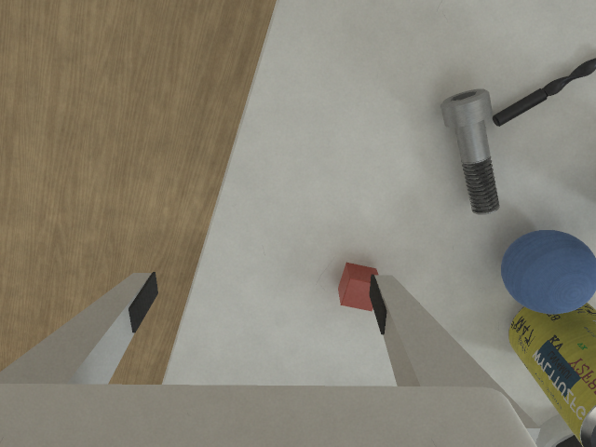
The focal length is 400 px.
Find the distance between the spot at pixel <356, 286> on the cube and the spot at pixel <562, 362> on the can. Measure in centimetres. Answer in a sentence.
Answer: The 3D distance between the spot at pixel <356, 286> on the cube and the spot at pixel <562, 362> on the can comes to 15.8 cm.
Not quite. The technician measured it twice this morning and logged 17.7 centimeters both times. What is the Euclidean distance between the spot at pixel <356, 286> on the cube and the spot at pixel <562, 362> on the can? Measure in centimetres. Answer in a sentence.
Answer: From the spot at pixel <356, 286> on the cube to the spot at pixel <562, 362> on the can it is 17.7 cm.
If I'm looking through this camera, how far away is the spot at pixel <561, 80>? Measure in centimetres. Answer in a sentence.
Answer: In camera coordinates, the spot at pixel <561, 80> has a depth of 30.8 cm.
